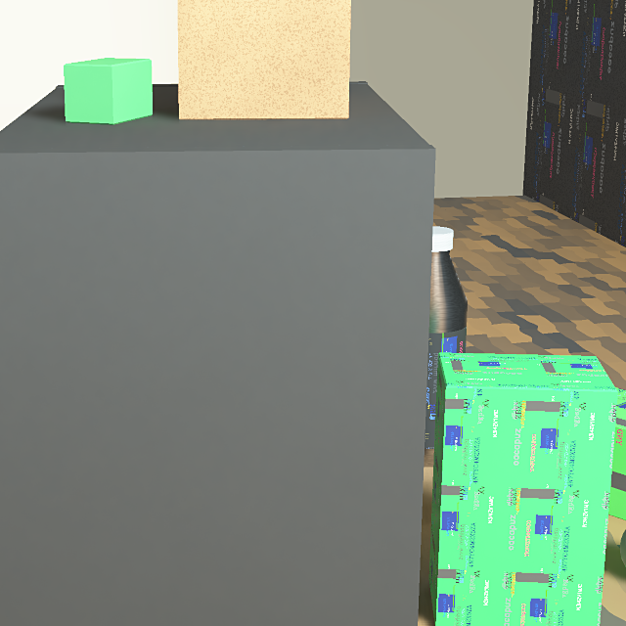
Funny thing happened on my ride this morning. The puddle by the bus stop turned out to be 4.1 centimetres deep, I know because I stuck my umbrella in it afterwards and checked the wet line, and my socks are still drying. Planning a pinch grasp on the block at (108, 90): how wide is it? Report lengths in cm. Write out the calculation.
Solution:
Depth ≈ 73.4 cm
Edges: (108, 58), (108, 124)
Size in the image = 124 - 58 = 66 px
Focal length ≈ 1310 px
Actual size = depth * size in the image / focal length = 73.4 * 66 / 1310 = 3.7 cm
